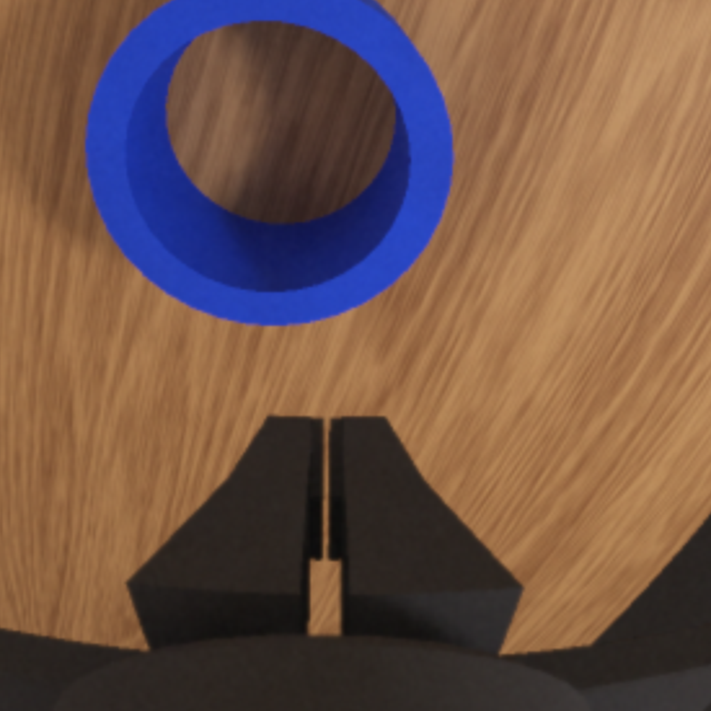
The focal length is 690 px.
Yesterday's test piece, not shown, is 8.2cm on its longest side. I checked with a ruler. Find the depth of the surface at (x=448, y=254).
24.1cm
